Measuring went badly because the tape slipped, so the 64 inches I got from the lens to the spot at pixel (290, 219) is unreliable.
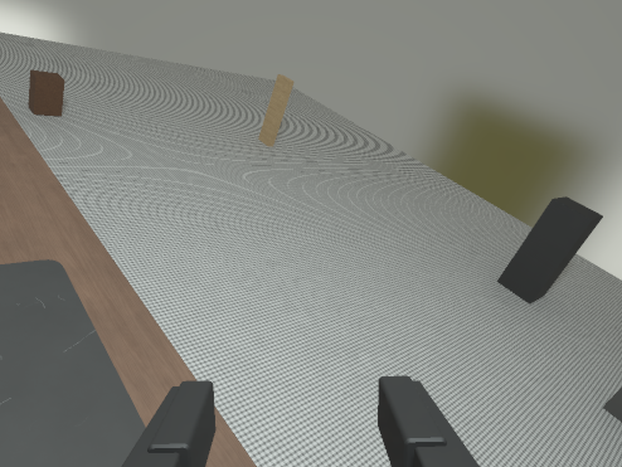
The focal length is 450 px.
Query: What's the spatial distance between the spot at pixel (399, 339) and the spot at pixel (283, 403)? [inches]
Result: 29
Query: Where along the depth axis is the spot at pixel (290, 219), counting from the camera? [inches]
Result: 105
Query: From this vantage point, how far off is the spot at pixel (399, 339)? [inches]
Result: 80
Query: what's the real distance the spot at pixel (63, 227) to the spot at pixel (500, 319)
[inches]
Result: 94
